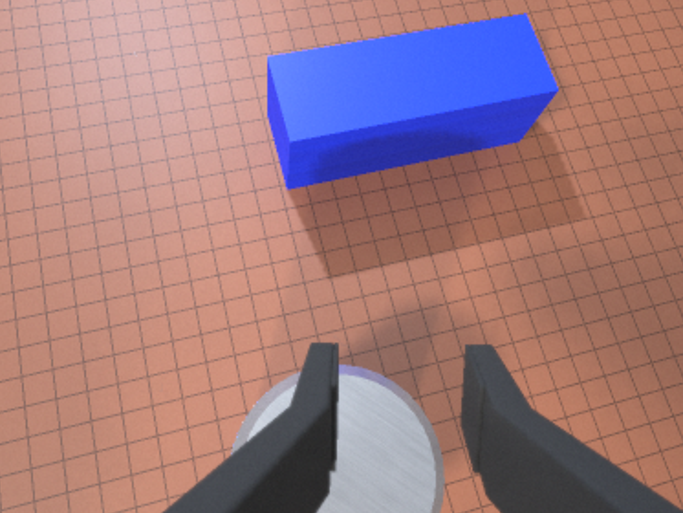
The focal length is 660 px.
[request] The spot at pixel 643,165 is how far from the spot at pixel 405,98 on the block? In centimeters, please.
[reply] 17.1 cm
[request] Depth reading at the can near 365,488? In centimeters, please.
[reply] 22.4 cm
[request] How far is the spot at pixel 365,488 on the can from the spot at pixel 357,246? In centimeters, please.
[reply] 16.5 cm
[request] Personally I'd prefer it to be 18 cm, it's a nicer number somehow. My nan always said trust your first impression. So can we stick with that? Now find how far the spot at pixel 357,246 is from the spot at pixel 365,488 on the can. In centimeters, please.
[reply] 16.5 cm
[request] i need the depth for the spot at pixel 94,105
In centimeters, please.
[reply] 37.6 cm
